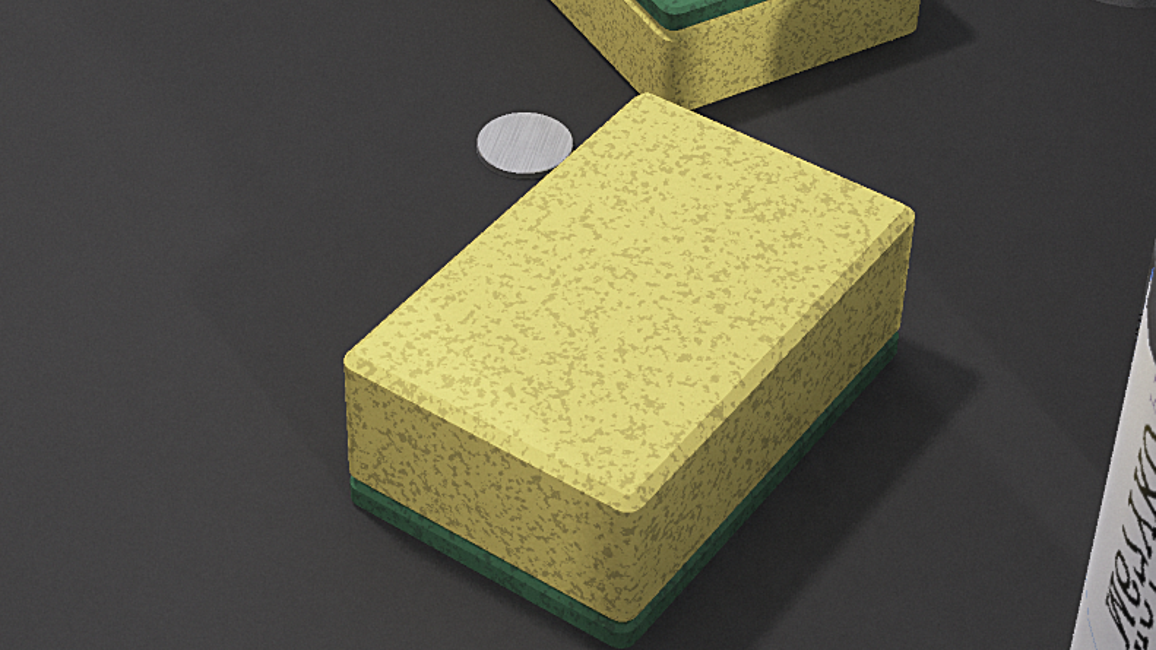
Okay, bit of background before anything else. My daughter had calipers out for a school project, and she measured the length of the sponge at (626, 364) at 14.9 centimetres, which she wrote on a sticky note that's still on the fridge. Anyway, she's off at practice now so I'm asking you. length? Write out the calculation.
True size = 14.9 cm, as given
Answer: 14.9 cm
